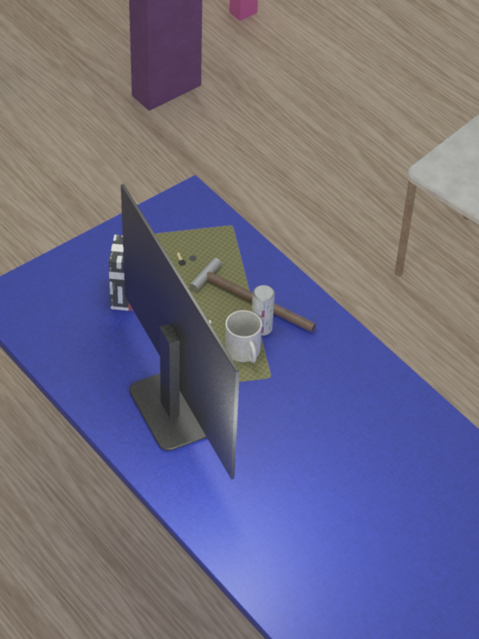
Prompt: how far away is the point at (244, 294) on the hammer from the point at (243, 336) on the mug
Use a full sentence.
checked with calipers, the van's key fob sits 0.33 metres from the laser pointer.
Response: The Euclidean distance from the point at (243, 336) on the mug to the point at (244, 294) on the hammer measures 0.12 metres.

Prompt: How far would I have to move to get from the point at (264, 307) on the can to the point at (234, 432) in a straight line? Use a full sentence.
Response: Taking depth into account, the point at (264, 307) on the can and the point at (234, 432) are 0.53 metres apart.

